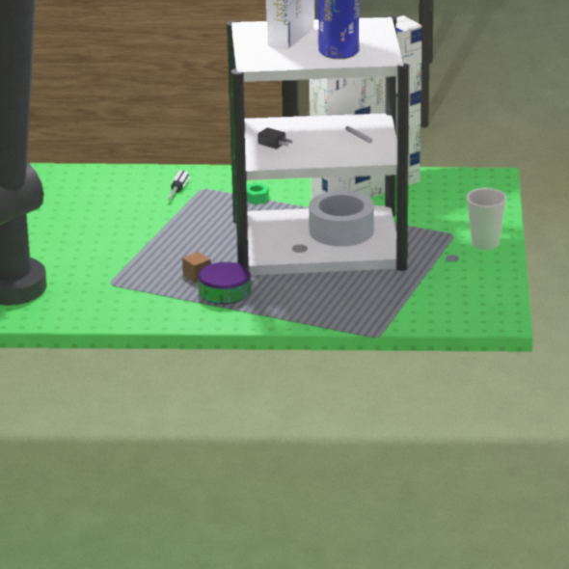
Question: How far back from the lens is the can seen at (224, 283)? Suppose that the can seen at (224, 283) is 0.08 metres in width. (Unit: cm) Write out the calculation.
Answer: Physical size: about 8.0 cm (given)
Edge pixels: (198, 283), (251, 283)
Size in the image = 251 - 198 = 53 px
Focal length: about 2350 px
Distance = focal length * physical size / size in the image = 2350 * 8.0 / 53 = 354.7 cm
